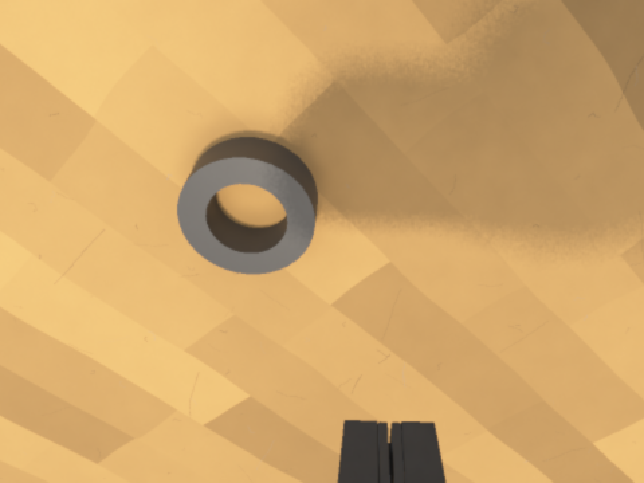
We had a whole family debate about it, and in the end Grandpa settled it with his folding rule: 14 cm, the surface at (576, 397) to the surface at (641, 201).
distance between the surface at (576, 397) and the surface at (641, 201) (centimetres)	14
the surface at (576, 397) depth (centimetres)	34
